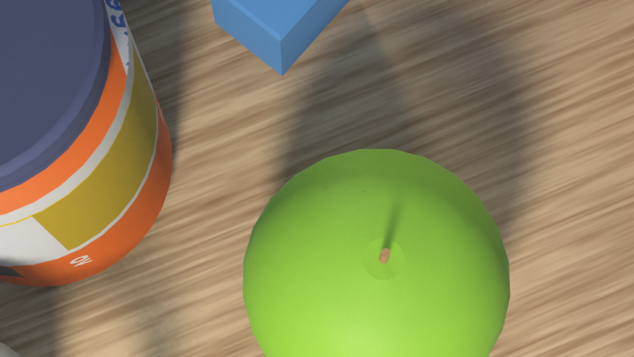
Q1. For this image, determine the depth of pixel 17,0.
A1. It's roughly 291 mm from the lens.

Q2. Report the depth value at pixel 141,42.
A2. About 427 mm from the camera.

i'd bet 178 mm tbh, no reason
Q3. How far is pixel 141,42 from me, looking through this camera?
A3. The camera is 427 mm from pixel 141,42.

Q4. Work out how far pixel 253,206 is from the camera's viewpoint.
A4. Roughly 412 mm.

